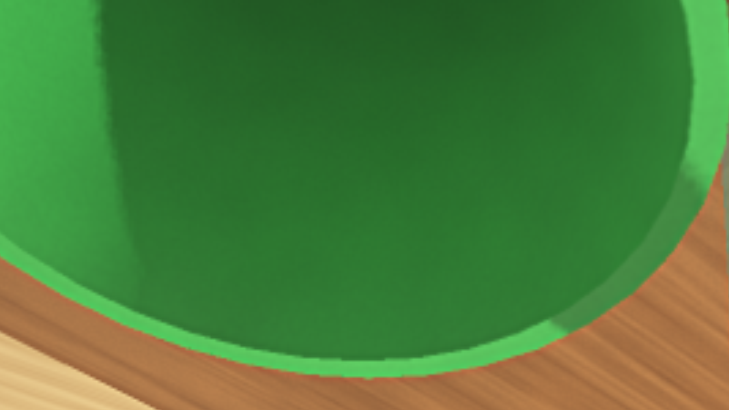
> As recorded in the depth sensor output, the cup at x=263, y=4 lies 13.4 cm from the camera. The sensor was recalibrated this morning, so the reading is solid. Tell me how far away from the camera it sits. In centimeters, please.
13.4 centimetres
